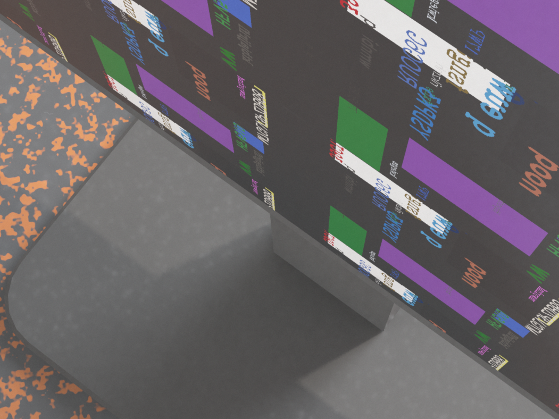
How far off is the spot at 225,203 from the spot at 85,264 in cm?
Approx. 6.2 centimeters.
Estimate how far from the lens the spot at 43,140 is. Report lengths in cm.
Approx. 52.3 centimeters.
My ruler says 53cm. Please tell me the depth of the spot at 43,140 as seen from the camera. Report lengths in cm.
53 centimeters.
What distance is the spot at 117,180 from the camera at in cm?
Approx. 51.4 centimeters.
